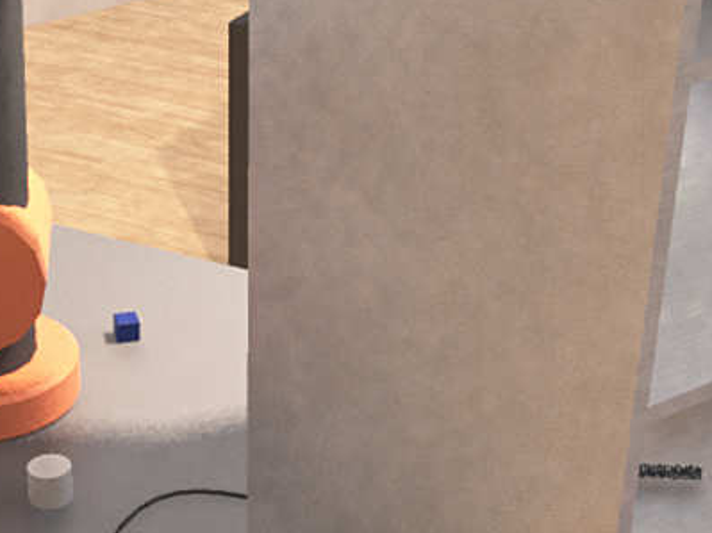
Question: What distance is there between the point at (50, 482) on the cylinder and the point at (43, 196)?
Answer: 21.9cm

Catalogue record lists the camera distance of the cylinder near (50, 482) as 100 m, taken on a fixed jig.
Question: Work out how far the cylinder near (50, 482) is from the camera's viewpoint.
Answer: Roughly 104.9cm. The 100 m figure must have the wrong number or unit.

